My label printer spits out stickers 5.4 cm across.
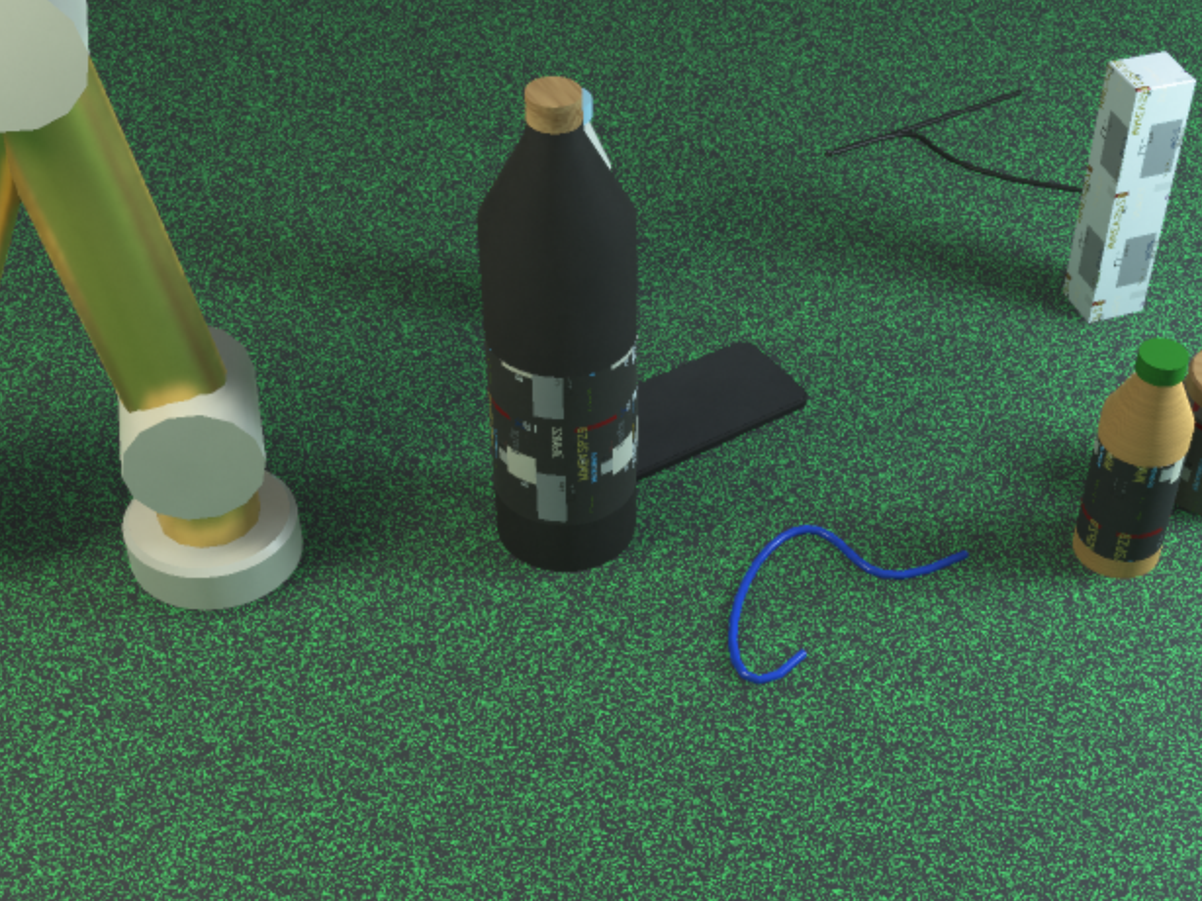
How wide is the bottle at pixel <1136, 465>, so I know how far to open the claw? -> 5.4 cm
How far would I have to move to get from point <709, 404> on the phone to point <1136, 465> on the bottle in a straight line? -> 30.7 cm
